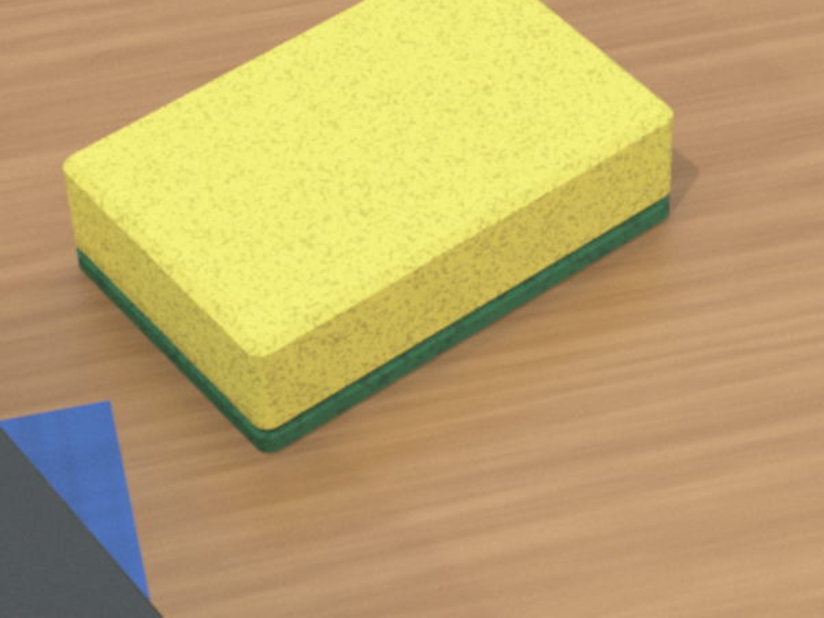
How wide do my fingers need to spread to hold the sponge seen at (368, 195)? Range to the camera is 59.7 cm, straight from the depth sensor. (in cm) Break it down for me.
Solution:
Distance = 59.7 cm (given)
Opposite edges: (287, 42), (464, 338)
Size in pixels = √((464 − 287)² + (338 − 42)²) = 345 px
Focal length ≈ 3160 px
Physical size = distance × size in pixels ÷ focal length = 59.7 × 345 ÷ 3160 = 6.5 cm
